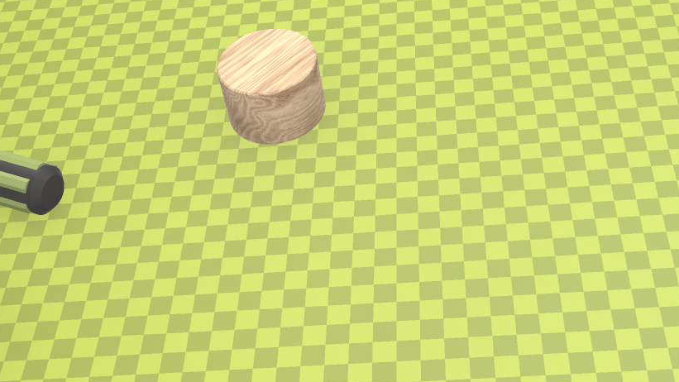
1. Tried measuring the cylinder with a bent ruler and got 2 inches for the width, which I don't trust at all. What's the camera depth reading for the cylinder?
17.8 inches
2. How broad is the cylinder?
1.6 inches
